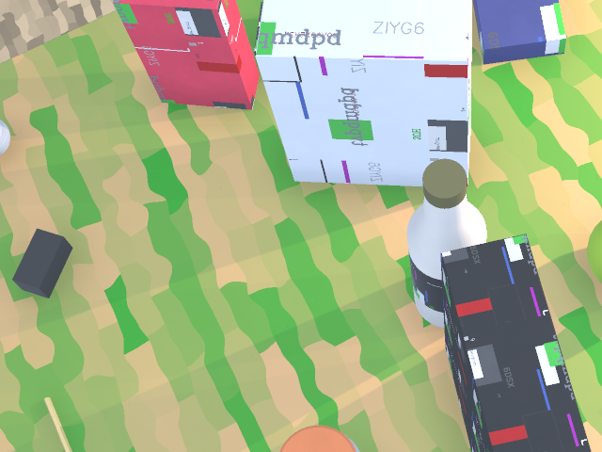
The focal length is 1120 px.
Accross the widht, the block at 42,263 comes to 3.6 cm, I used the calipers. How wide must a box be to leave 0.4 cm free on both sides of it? That would be 4.4 cm.
